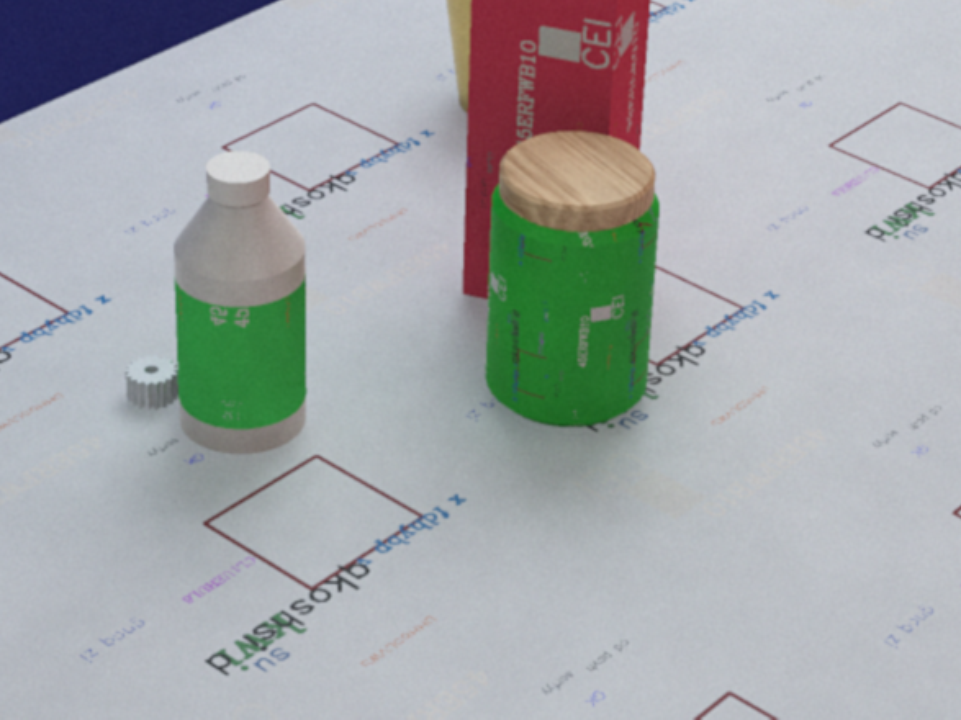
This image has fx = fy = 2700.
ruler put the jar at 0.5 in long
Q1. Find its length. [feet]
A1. About 0.5 ft, going by the photo. Is 0.5 in a typo?

